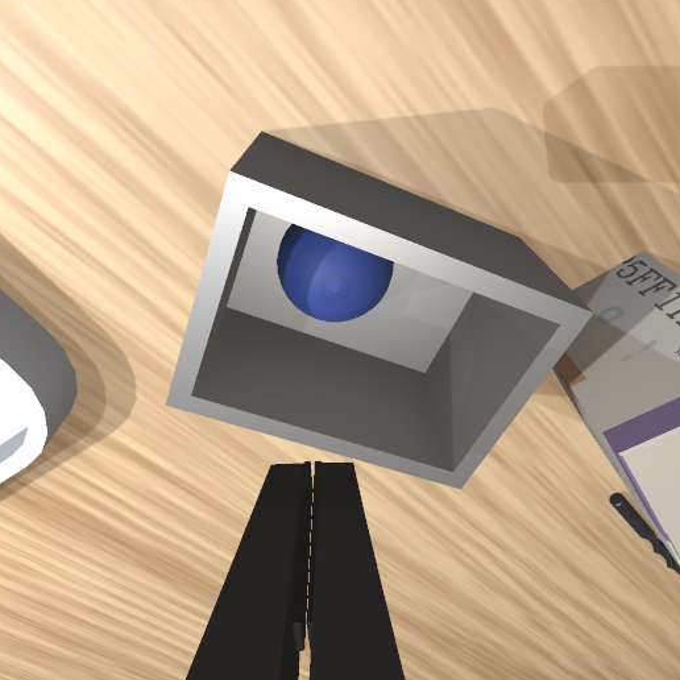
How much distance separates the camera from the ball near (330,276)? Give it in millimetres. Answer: 149 millimeters
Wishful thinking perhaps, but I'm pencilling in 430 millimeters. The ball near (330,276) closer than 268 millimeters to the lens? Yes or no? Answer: yes
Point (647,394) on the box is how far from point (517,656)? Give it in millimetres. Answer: 296 millimeters
